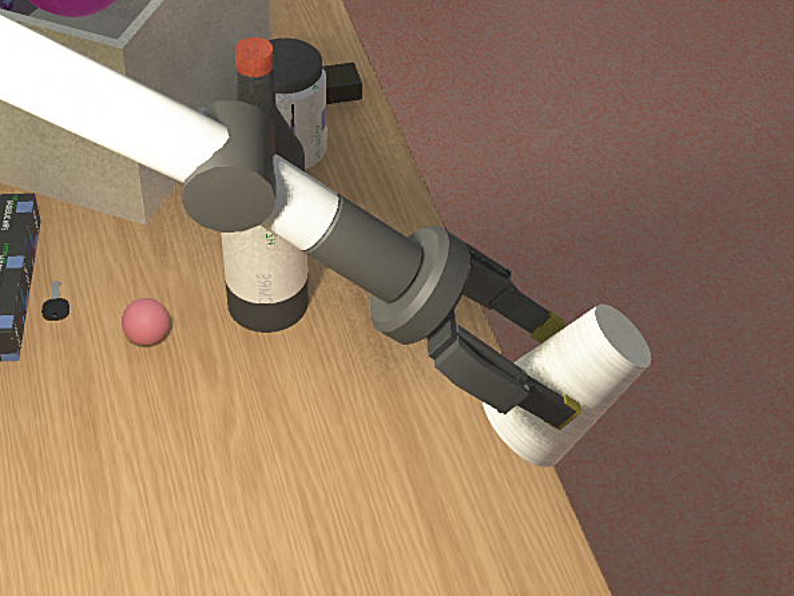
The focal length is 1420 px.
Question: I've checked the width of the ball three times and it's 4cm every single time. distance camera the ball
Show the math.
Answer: Real span ≈ 4.0 cm (as stated)
Endpoints: (122, 321), (169, 321)
Apparent span = 169 - 122 = 47 px
Depth = focal length · real span / apparent span = 1420 · 4.0 / 47 = 120.9 cm
